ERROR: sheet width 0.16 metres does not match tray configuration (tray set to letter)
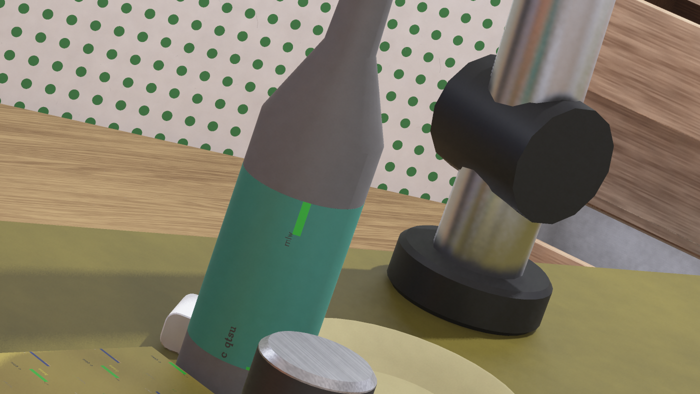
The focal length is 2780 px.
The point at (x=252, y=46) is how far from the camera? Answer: The point at (x=252, y=46) has a depth from the camera of 4.32 metres.
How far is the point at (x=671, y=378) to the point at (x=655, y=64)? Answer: In the real scene, the point at (x=671, y=378) and the point at (x=655, y=64) are separated by 1.12 metres, point to point.
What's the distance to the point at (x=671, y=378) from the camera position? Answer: The point at (x=671, y=378) sits 2.01 metres from the camera.
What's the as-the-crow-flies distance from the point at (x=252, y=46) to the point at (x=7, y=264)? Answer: The direct distance between the point at (x=252, y=46) and the point at (x=7, y=264) works out to 2.54 metres.
